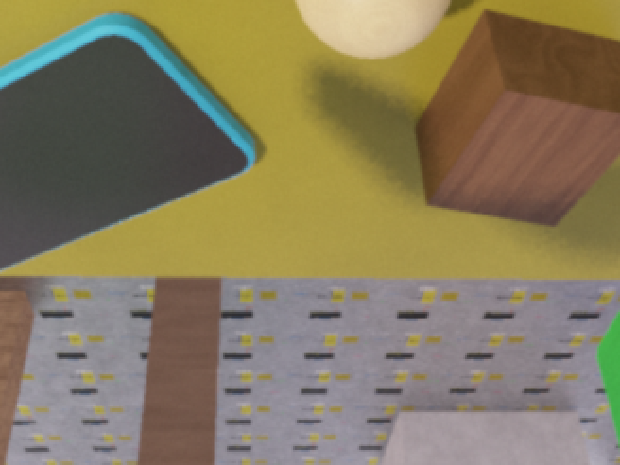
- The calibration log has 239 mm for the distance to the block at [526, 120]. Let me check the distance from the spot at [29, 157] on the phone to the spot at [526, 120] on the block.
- 168 mm
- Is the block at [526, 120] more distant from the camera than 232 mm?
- yes
